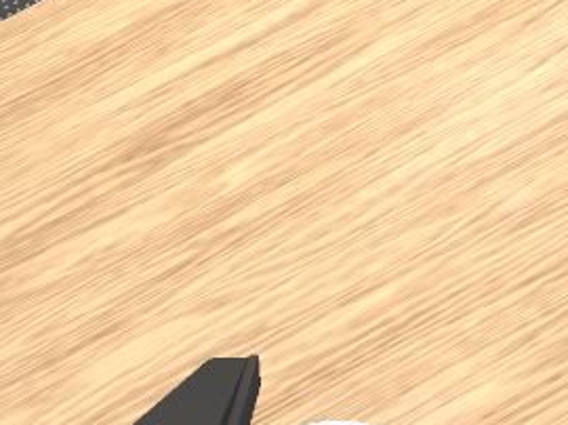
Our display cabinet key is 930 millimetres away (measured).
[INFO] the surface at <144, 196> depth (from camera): 380 millimetres.
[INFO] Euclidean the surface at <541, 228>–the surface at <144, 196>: 185 millimetres.
